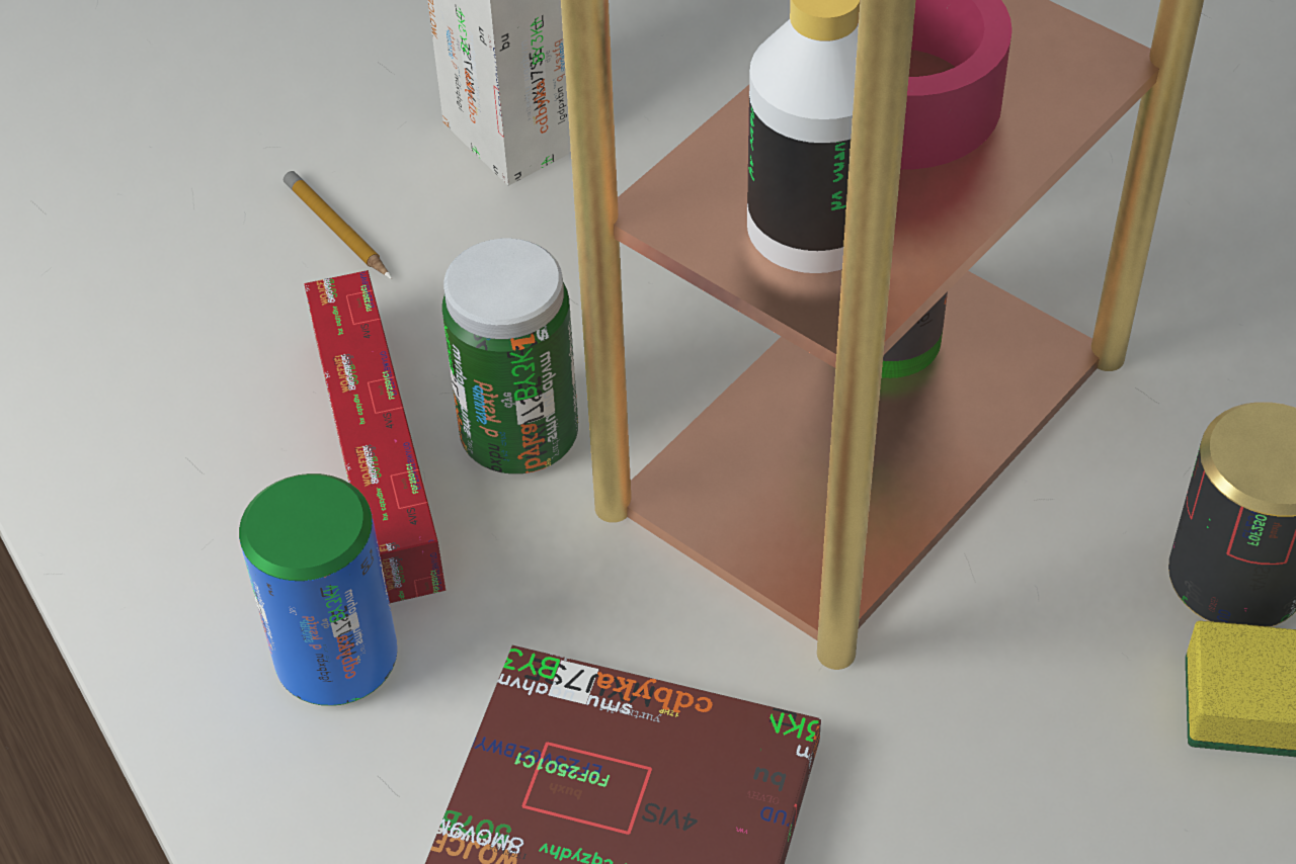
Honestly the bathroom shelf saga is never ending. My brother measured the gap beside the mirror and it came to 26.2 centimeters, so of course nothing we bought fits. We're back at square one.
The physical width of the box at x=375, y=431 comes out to 3.8 centimeters.
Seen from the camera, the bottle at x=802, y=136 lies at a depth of 97.1 centimeters.
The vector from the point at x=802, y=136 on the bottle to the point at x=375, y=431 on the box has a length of 35.8 centimeters.
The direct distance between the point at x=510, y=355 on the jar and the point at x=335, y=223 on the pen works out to 25.4 centimeters.
